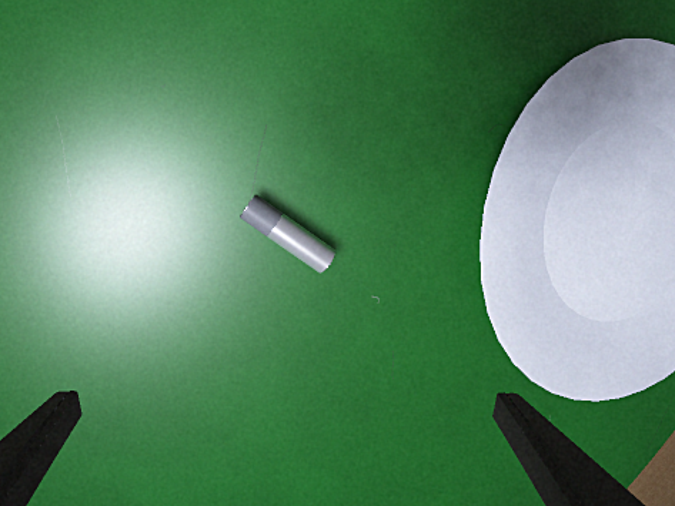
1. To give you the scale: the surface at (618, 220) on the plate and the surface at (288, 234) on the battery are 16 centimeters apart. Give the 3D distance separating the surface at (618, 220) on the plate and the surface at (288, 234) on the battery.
16 centimeters
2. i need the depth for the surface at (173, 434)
24.1 centimeters
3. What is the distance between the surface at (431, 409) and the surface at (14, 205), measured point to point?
22.2 centimeters
